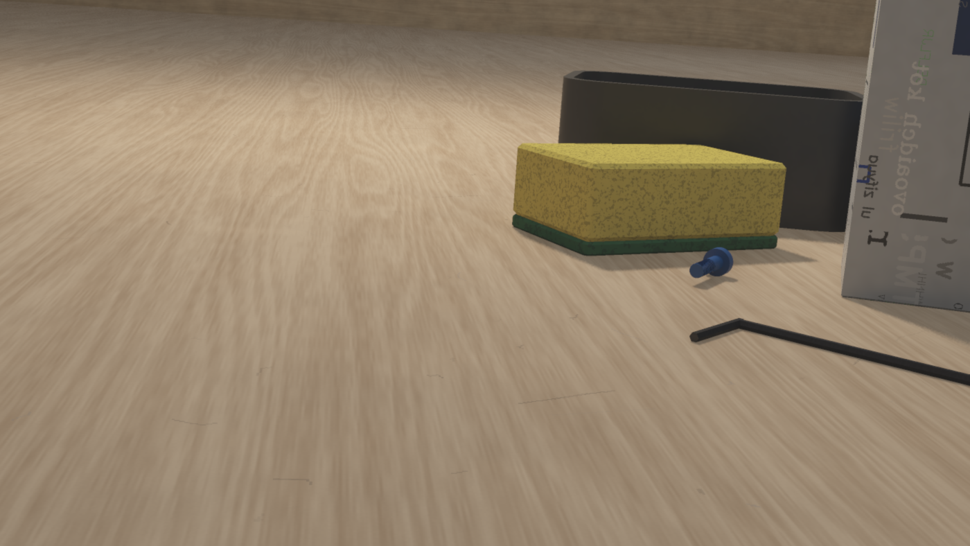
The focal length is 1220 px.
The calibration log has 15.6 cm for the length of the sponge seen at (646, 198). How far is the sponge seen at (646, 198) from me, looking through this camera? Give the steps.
Real size = 15.6 cm (given)
Opposite edges: (514, 199), (782, 201)
Apparent size = sqrt((782 - 514)^2 + (201 - 199)^2) = 268 px
Distance from the camera = focal length * real size / apparent size = 1220 * 15.6 / 268 = 71.0 cm
